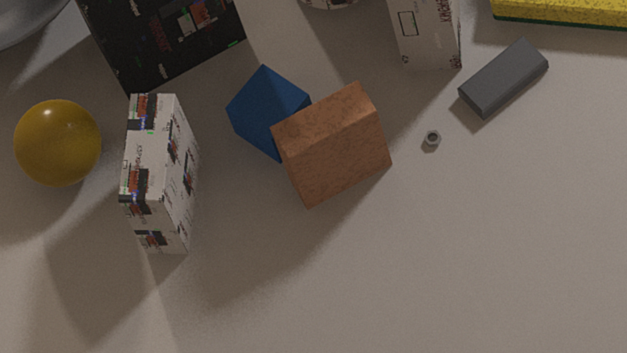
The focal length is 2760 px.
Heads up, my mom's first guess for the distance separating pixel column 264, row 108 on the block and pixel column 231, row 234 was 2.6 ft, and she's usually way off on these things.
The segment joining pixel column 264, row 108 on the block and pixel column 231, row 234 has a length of 0.3 ft.
